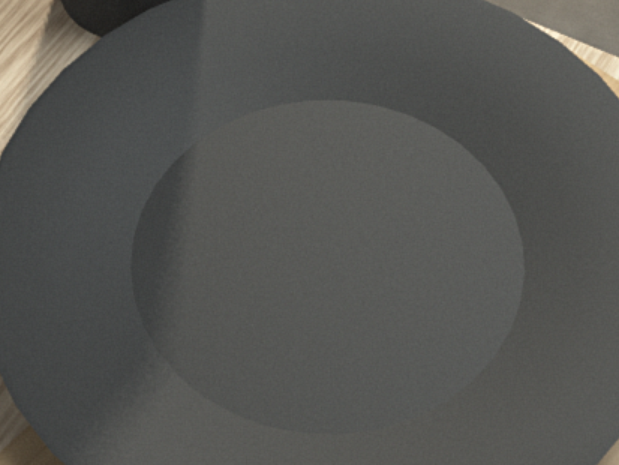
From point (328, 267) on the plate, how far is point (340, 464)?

72 millimetres

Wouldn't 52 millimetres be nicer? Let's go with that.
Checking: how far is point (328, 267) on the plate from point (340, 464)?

72 millimetres

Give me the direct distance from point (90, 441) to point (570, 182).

181 millimetres

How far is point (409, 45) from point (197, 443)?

168 millimetres

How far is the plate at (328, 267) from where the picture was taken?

514 millimetres

